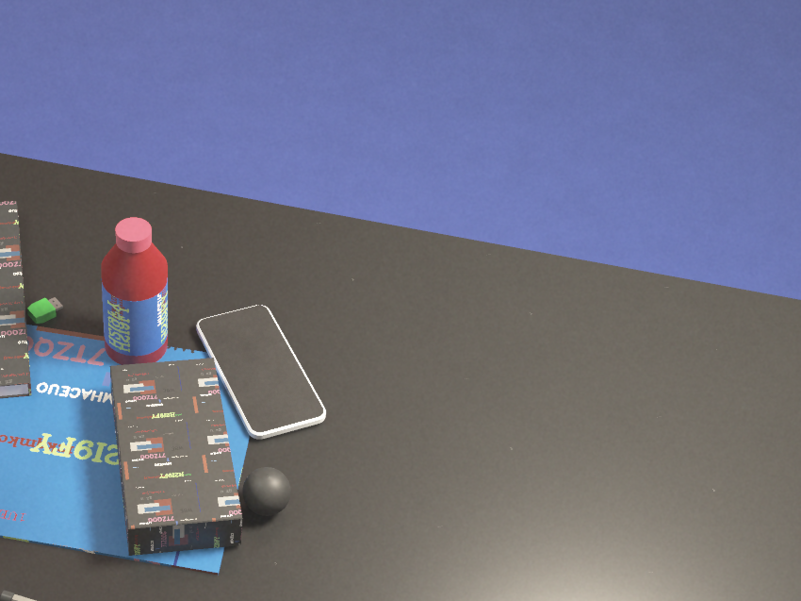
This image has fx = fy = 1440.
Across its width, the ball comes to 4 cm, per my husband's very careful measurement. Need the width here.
4 cm wide.
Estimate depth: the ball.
That's 122 cm.
